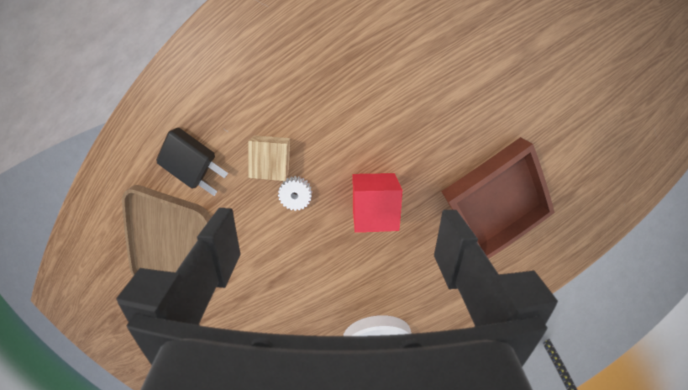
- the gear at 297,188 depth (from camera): 252 mm.
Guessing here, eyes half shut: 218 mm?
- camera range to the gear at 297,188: 252 mm.
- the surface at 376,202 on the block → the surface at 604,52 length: 296 mm.
